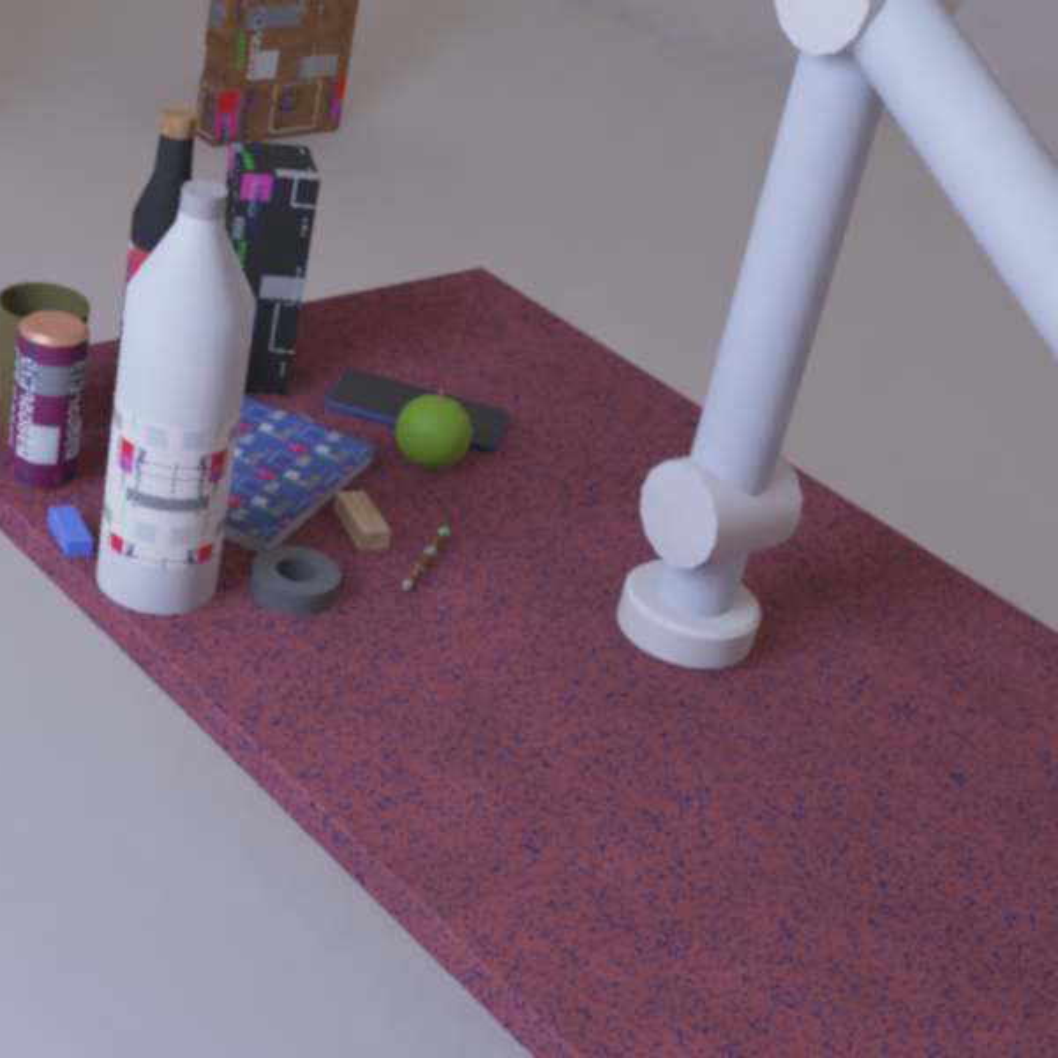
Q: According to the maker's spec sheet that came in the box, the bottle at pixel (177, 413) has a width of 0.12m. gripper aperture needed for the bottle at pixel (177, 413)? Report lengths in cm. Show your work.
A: Actual size: about 12.0 cm (from the question)
No estimate is needed, so the answer is 12.0 cm.
